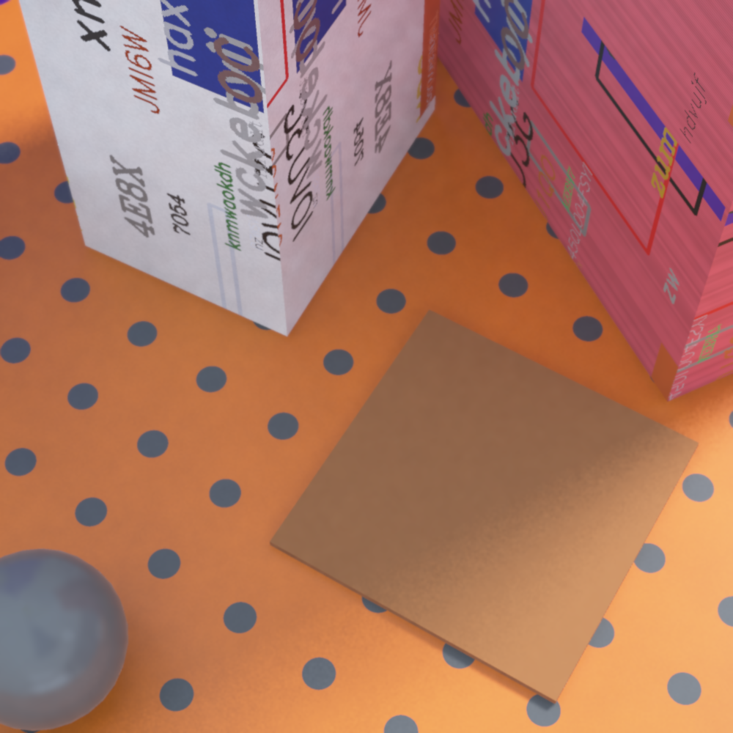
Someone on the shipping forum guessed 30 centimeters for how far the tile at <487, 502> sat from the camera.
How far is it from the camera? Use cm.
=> 41.5
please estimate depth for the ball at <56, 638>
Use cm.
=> 35.6
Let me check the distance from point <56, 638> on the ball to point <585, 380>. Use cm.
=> 16.4
